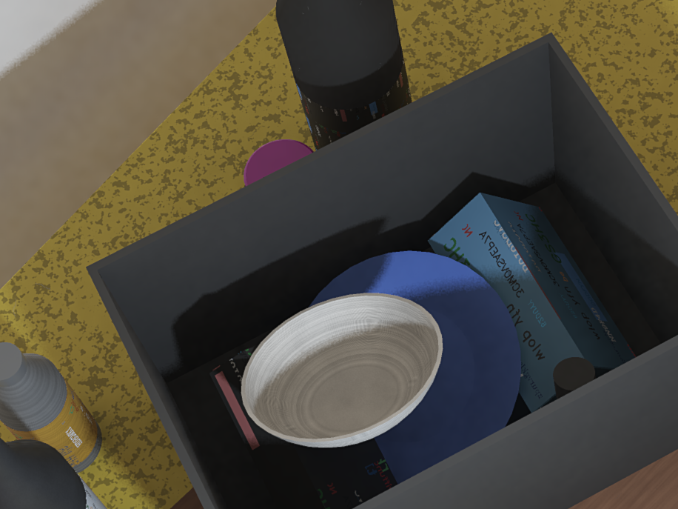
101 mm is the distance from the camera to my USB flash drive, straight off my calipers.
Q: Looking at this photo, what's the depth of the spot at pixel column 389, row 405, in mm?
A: Somewhere near 1215 mm.
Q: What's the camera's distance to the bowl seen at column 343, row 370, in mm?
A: The camera is 1257 mm from the bowl seen at column 343, row 370.
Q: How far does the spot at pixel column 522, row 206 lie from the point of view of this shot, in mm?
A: It's roughly 1388 mm from the lens.
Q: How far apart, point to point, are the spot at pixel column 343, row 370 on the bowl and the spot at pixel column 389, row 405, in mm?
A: It comes to 58 mm.
